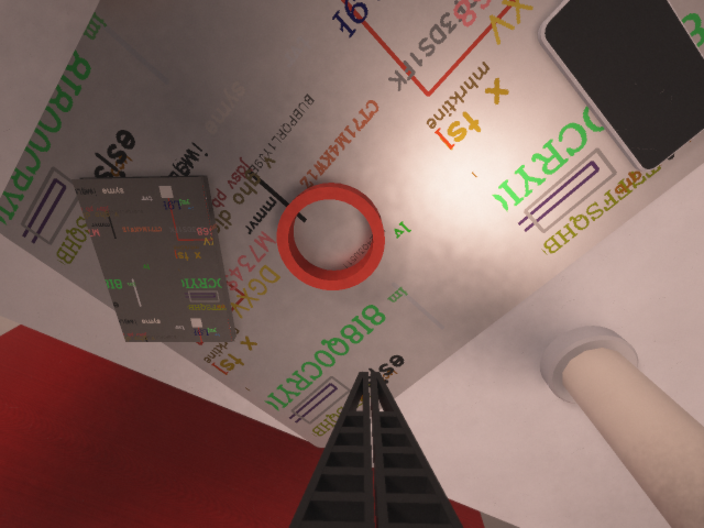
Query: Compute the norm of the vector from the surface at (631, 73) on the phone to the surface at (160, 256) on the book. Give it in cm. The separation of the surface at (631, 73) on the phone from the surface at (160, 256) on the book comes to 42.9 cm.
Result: 42.9
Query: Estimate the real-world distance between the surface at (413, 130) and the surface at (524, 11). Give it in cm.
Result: 11.3
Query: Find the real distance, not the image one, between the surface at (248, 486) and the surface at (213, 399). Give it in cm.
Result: 29
